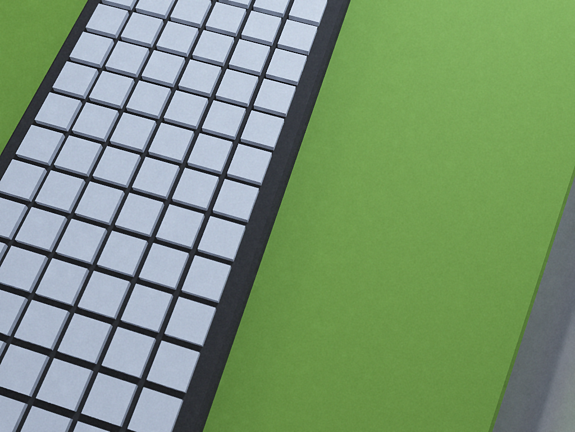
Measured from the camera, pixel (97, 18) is 31.7 centimeters away.
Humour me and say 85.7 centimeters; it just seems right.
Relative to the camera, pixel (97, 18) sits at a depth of 31.7 centimeters.
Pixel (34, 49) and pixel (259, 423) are 22.3 centimeters apart.
